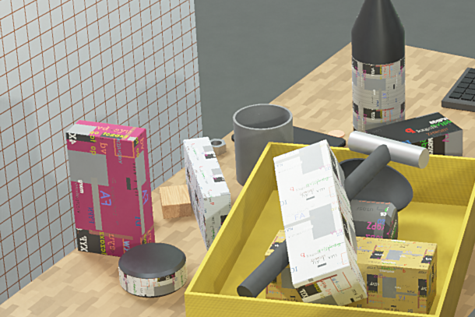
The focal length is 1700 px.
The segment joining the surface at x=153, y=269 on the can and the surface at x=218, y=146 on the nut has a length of 0.4 m.
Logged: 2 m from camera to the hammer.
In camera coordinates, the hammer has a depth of 2 m.
